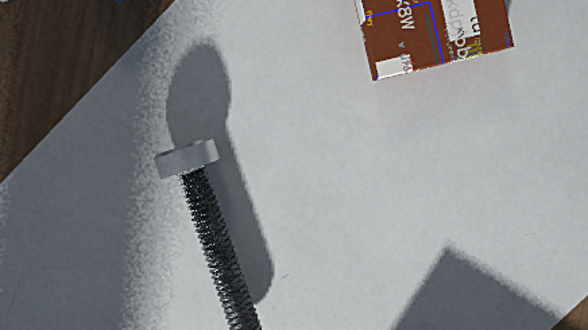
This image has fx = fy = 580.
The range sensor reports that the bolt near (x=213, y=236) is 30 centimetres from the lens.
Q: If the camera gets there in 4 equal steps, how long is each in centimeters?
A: 7.5 cm
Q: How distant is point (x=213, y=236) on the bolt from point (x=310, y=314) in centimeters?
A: 7.3 cm
